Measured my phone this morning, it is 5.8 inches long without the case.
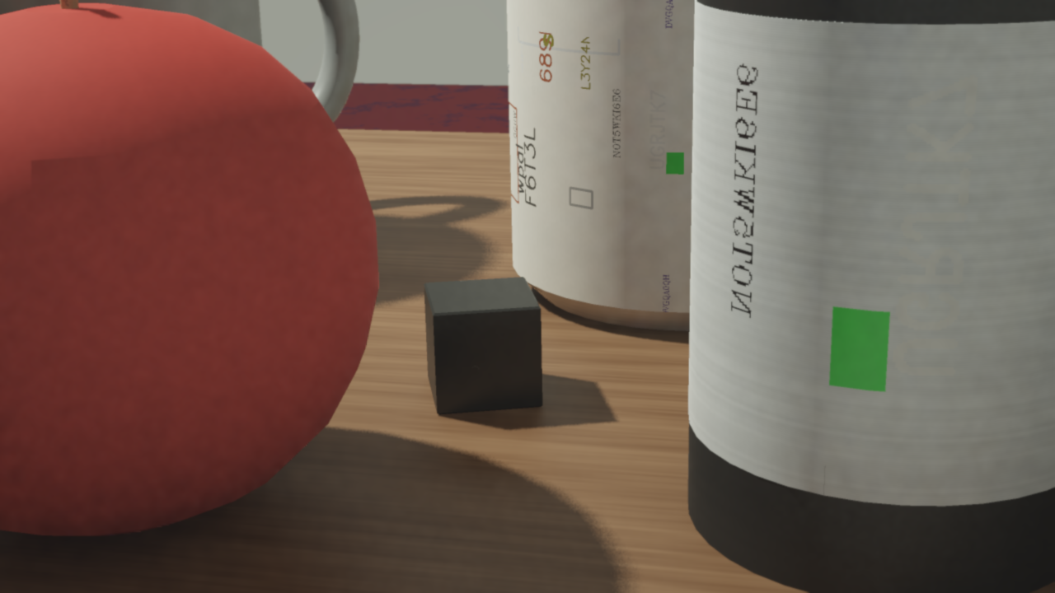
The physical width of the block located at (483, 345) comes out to 0.8 inches.
